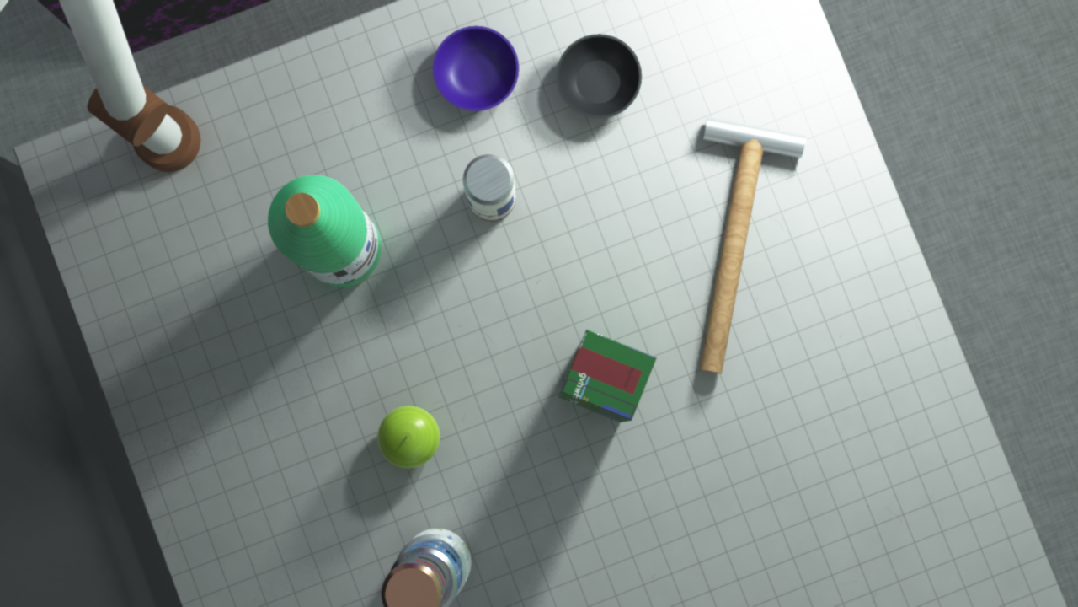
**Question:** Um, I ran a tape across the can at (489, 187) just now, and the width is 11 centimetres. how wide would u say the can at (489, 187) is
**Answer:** 11 centimetres

